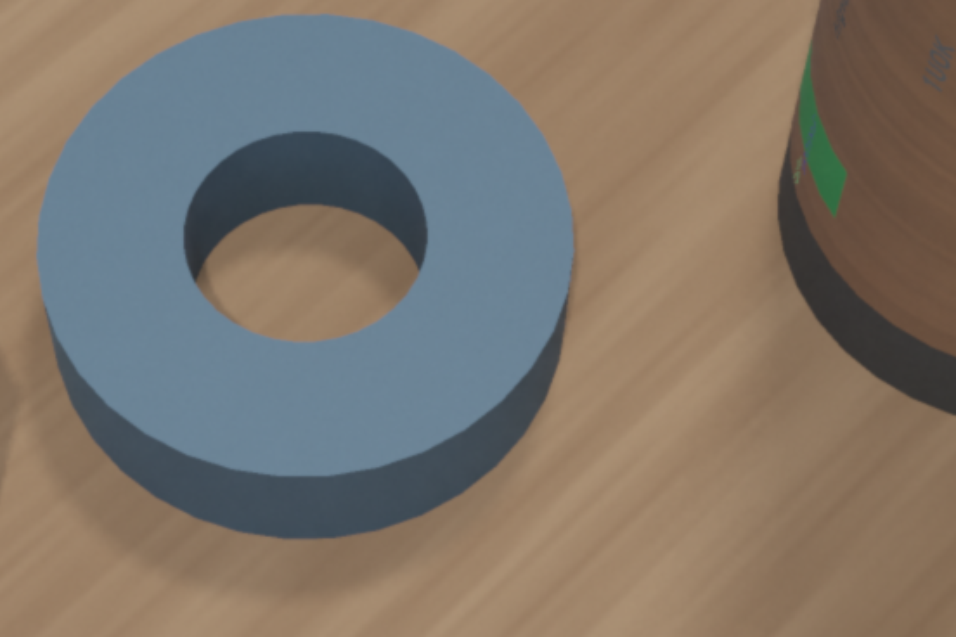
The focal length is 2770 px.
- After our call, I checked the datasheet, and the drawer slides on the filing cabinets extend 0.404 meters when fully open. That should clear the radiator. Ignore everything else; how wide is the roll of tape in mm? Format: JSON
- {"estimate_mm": 69}
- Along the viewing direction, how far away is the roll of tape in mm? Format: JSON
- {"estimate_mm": 349}
